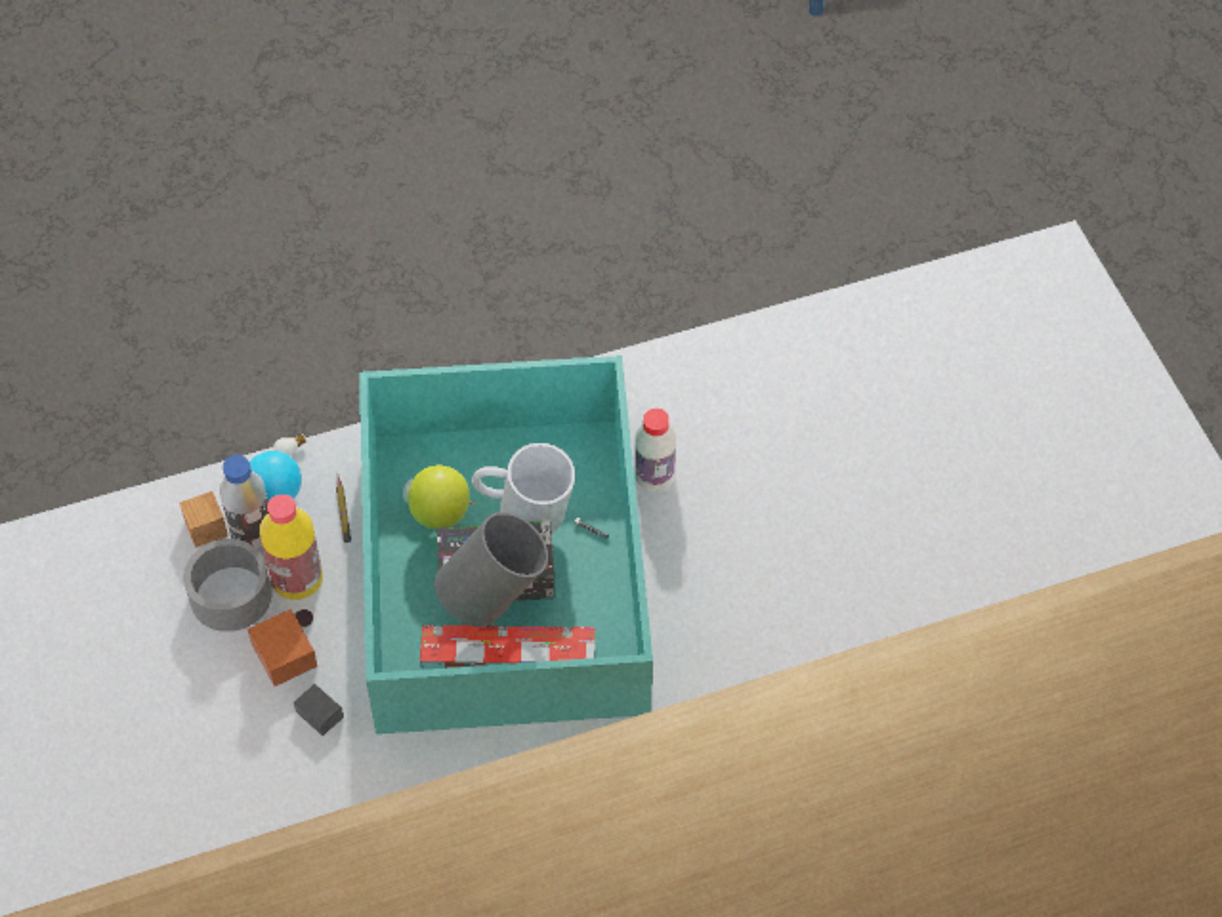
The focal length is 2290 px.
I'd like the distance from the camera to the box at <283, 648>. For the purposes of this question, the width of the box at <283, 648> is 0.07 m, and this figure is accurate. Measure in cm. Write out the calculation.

Real size = 7.0 cm (given)
Endpoints: (261, 658), (305, 636)
Size in the image = sqrt((305 - 261)**2 + (658 - 636)**2) = 49 px
Distance = focal length * real size / size in the image = 2290 * 7.0 / 49 = 327.1 cm
